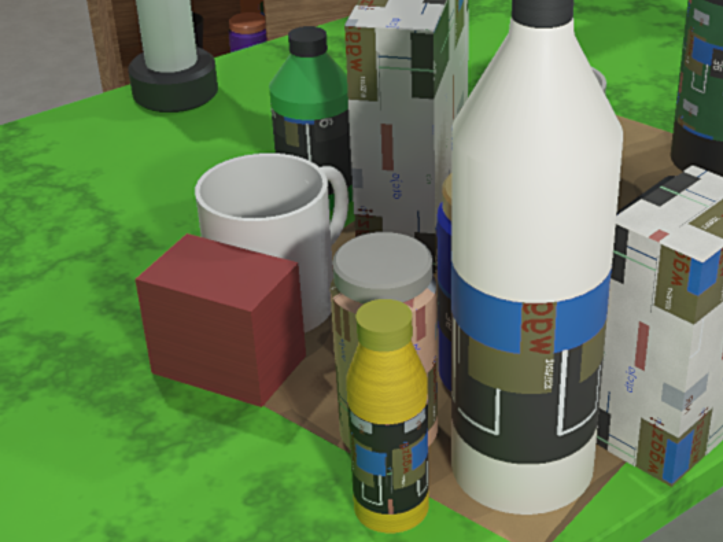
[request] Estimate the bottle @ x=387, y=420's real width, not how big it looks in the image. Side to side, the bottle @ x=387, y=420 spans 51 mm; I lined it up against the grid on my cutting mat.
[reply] In reality, the bottle @ x=387, y=420 is 51 mm wide.
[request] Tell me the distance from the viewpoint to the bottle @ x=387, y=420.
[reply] The camera sees the bottle @ x=387, y=420 at a depth of 806 mm.
